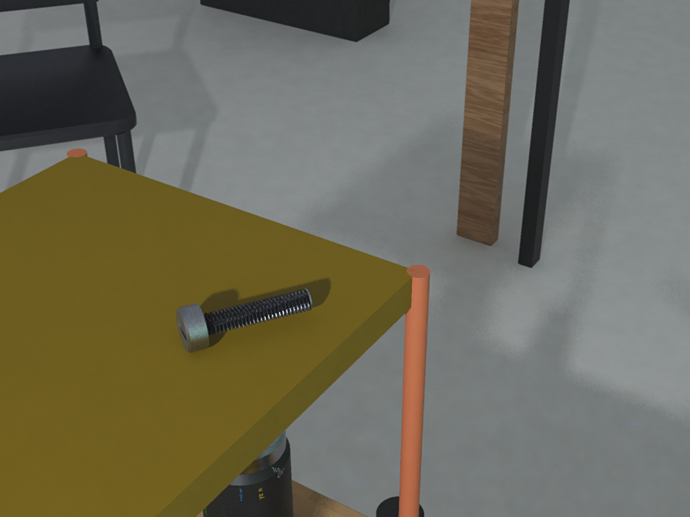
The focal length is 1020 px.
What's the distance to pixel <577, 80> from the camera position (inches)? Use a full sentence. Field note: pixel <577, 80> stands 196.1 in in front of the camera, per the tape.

Pixel <577, 80> has a depth from the camera of 196.1 in.

